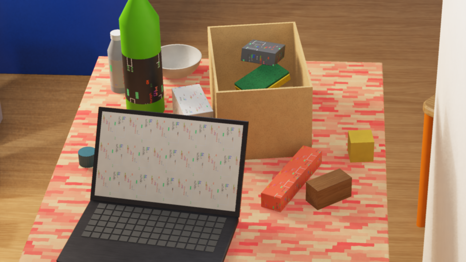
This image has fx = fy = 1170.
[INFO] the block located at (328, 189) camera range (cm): 234
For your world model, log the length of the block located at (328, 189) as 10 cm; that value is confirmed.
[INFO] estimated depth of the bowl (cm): 288
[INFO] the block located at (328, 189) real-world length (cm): 10
